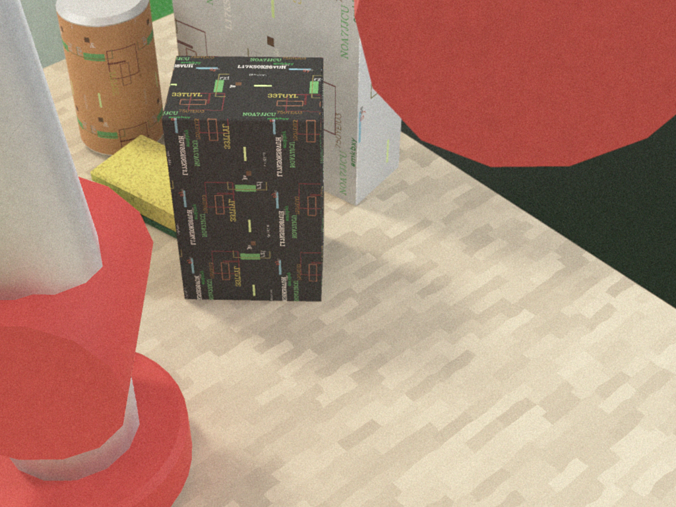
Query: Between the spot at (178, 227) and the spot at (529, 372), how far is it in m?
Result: It comes to 0.237 m.
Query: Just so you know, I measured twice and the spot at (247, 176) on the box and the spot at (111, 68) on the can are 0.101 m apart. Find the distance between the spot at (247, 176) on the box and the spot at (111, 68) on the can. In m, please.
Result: Based on your figure, 0.101 m.
